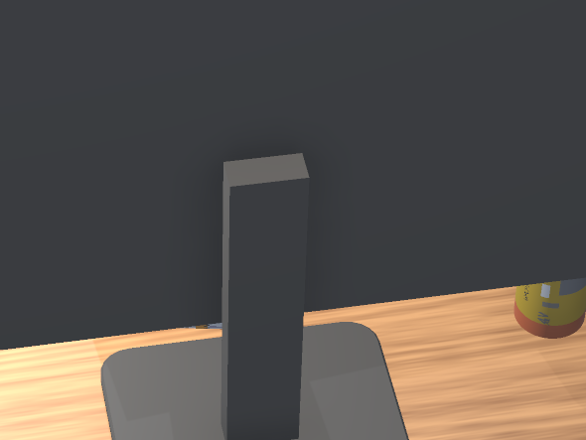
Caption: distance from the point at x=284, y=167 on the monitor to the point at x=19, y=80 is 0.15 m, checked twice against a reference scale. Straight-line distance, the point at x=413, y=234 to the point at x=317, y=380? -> around 0.14 m
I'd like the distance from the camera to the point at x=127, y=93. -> around 1.31 m
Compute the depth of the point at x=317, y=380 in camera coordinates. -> around 1.52 m
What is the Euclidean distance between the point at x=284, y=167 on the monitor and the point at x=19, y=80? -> 0.15 m
